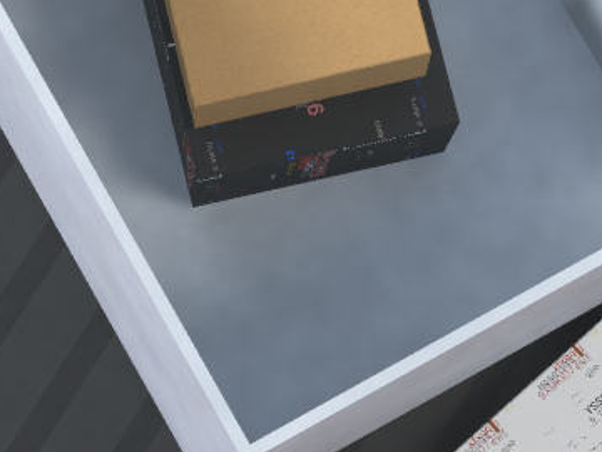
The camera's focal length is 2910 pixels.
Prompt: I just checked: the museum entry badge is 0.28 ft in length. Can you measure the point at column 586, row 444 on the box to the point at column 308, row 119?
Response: 0.7 ft

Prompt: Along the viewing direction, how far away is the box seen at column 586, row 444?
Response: 4.8 ft

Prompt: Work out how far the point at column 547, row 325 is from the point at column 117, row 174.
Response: 0.8 ft

